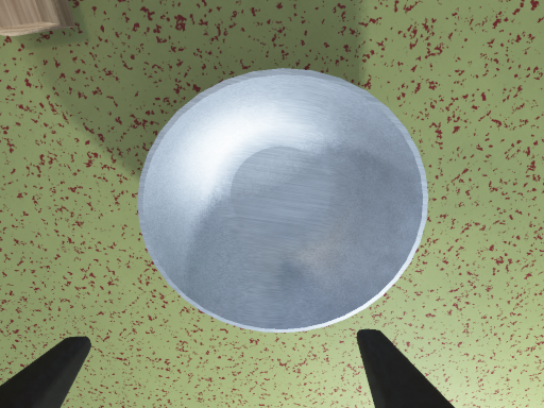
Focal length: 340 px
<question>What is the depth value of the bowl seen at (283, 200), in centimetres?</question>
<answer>The scene depth at the bowl seen at (283, 200) is 24.6 cm.</answer>
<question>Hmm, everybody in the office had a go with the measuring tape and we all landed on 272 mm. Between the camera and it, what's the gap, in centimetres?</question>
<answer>The depth of the bowl seen at (283, 200) is 27.2 cm.</answer>
